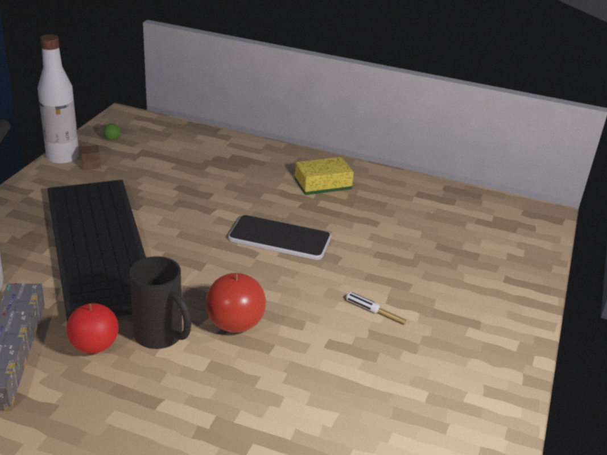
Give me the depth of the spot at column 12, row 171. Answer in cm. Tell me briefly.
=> Close to 250.3cm.
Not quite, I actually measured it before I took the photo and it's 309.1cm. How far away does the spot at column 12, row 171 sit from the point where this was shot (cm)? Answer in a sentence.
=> The depth is 309.1cm.
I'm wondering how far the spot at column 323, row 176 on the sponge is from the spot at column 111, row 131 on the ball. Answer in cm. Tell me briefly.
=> 53.4cm
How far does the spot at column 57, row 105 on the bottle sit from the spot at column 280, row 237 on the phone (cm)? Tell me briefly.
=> Straight line: 58.6cm.
